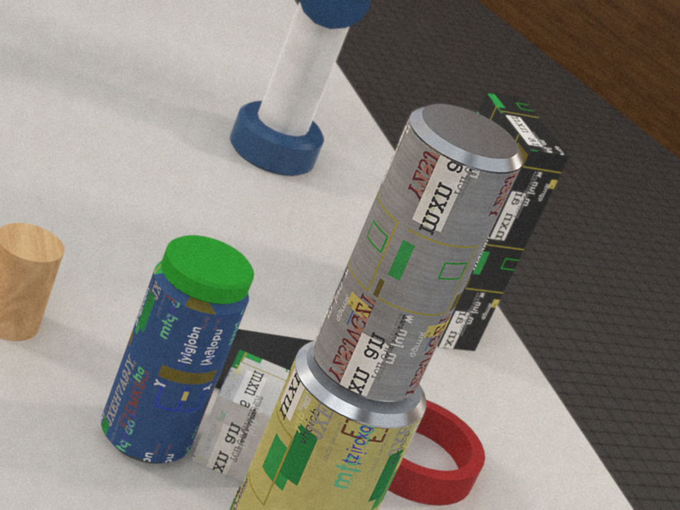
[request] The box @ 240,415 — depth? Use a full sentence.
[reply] The camera depth at the box @ 240,415 is 1.113 metres.
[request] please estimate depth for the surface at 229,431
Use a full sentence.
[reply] Relative to the camera, the surface at 229,431 sits at a depth of 1.12 metres.
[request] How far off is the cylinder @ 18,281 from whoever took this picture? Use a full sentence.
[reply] The cylinder @ 18,281 sits 1.153 metres from the camera.
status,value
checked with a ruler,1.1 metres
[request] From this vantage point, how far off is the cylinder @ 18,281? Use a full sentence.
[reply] Measured from the camera, the cylinder @ 18,281 is 1.1 metres away.
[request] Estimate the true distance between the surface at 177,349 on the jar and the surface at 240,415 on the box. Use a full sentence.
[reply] A string stretched from the surface at 177,349 on the jar to the surface at 240,415 on the box would measure 0.073 metres.
